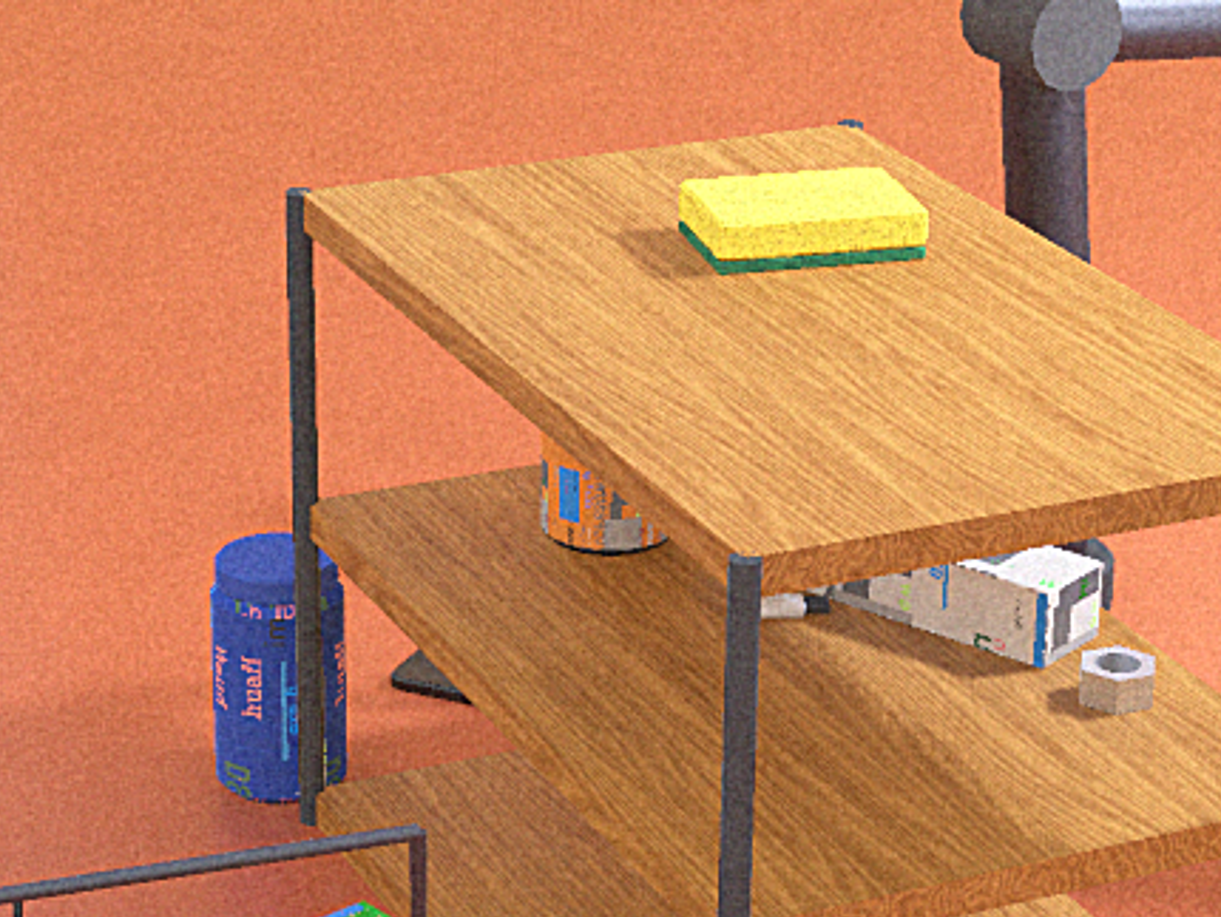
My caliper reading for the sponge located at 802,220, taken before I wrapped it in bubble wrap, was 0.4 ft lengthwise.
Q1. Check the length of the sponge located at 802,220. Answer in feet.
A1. It's 0.4 ft long.

